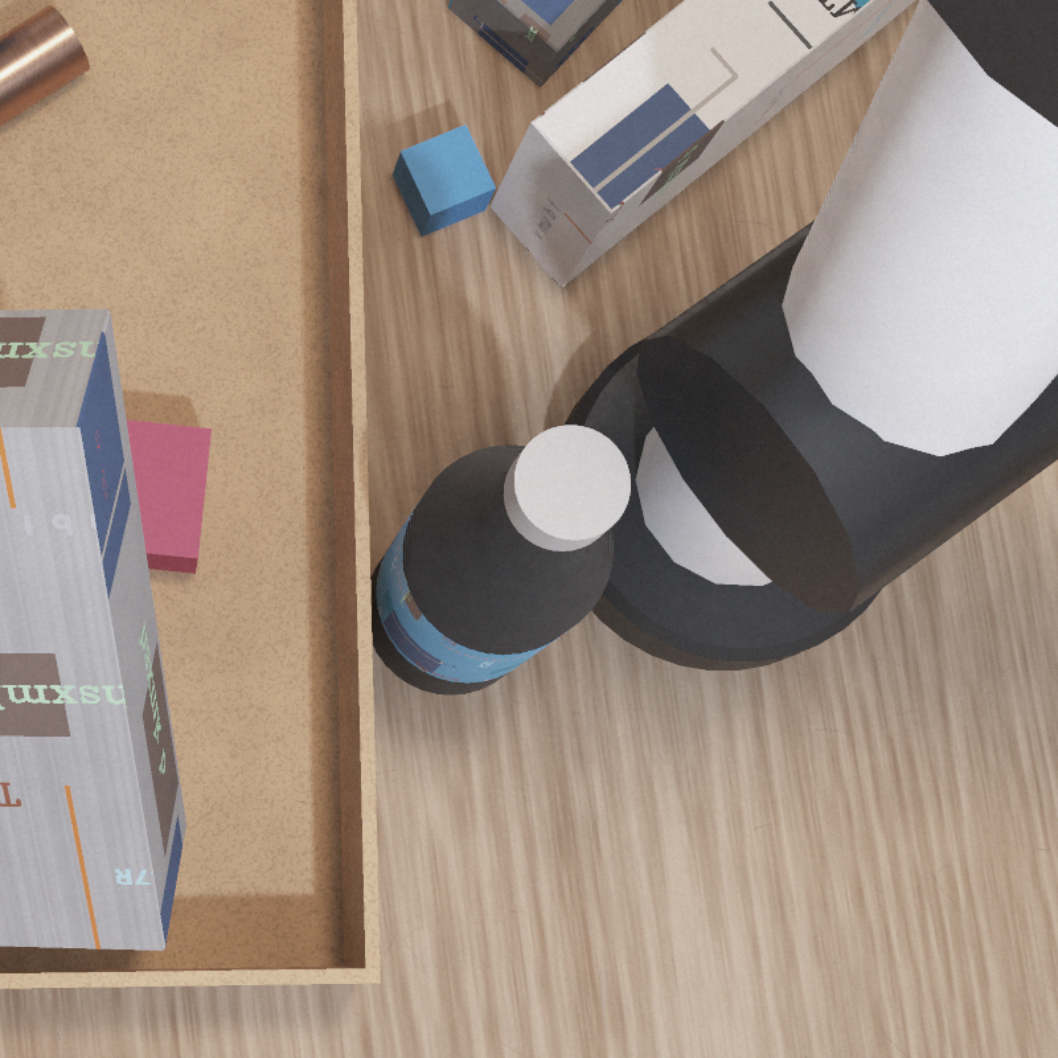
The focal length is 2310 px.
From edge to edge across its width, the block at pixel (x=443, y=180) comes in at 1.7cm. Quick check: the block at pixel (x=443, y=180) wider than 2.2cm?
Nope
